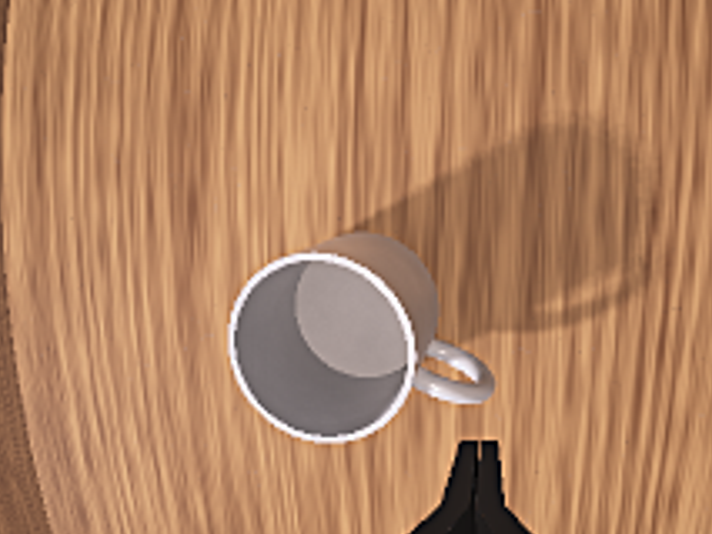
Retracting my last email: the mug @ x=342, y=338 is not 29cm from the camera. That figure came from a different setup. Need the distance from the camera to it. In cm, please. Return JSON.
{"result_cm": 35.7}
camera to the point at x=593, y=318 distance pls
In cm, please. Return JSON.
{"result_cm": 32.7}
